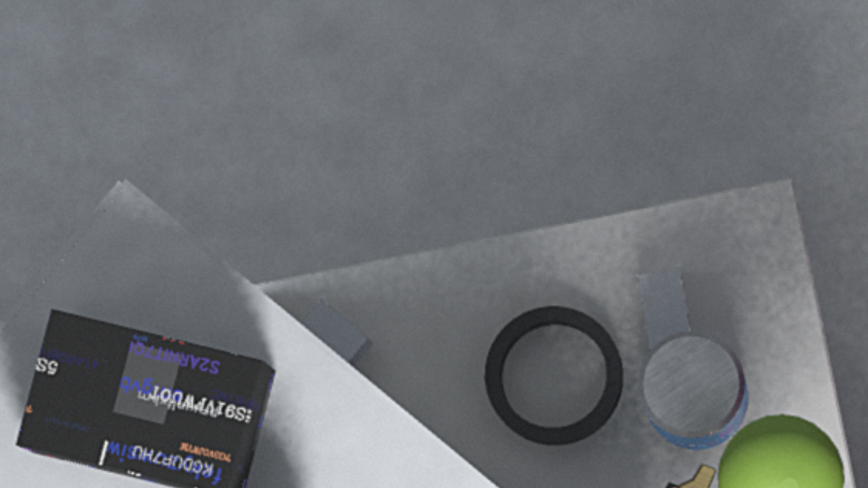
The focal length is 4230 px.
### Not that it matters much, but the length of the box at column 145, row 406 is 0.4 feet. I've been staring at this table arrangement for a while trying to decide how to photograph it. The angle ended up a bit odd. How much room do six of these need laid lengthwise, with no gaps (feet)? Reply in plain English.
Going by the figure you gave, it's 2.4 feet.

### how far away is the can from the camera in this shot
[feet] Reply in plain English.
The can has a depth from the camera of 8.9 feet.

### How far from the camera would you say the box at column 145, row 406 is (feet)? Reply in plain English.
The box at column 145, row 406 has a depth from the camera of 7.3 feet.

